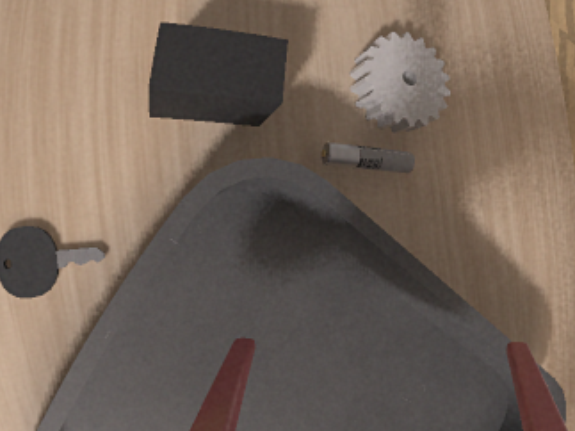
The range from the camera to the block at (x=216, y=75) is 14.9 centimetres.
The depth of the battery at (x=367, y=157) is 19.5 centimetres.
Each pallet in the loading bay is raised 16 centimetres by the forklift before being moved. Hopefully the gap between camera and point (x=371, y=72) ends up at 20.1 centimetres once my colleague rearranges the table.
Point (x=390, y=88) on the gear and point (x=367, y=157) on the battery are 3.4 centimetres apart.
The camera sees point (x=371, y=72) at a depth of 19.1 centimetres.
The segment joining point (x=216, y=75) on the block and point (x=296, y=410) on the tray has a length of 14.5 centimetres.
